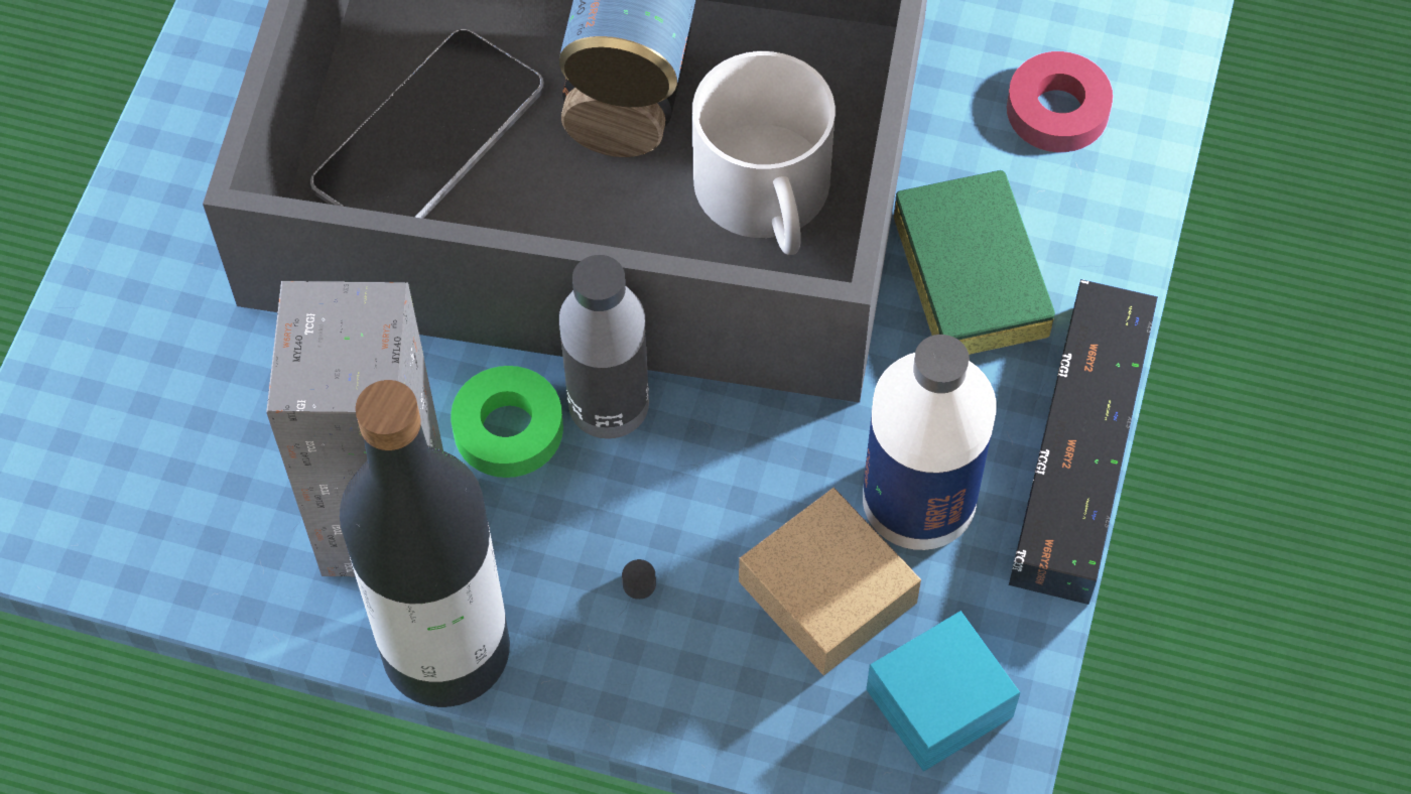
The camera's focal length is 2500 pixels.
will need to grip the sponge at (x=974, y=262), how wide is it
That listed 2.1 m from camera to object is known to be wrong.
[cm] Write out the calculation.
Distance ≈ 156.8 cm
Edges: (915, 282), (1030, 245)
Apparent size = √((1030 − 915)² + (282 − 245)²) = 121 px
True size = distance × apparent size ÷ focal length = 156.8 × 121 ÷ 2500 = 7.6 cm
